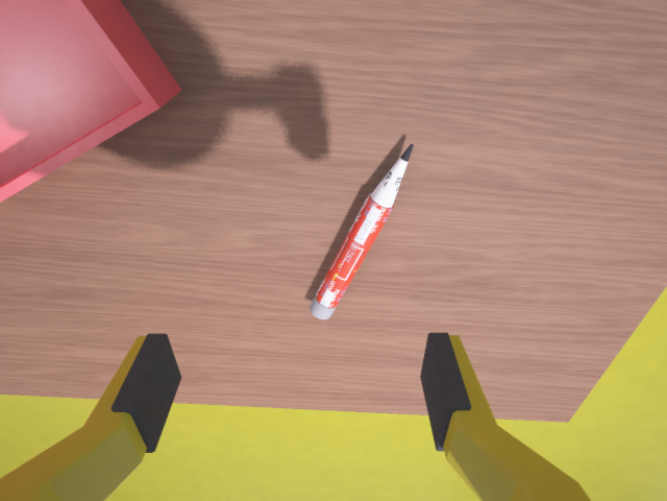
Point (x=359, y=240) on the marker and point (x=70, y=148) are 13.1 centimetres apart.
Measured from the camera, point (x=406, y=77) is 17.5 centimetres away.
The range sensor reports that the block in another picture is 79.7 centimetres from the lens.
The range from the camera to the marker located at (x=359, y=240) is 20.7 centimetres.
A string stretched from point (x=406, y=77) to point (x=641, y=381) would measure 153.6 centimetres.
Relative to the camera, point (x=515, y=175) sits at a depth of 20.2 centimetres.
